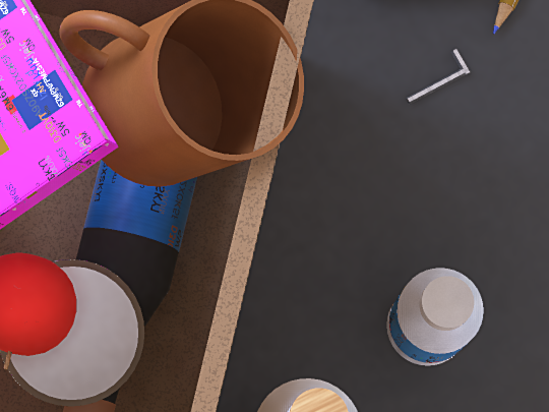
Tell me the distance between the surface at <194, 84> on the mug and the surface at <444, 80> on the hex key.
215 millimeters
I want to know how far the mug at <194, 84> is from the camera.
1204 millimeters
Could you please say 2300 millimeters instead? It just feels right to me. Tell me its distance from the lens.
1204 millimeters
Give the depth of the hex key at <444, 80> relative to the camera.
1355 millimeters
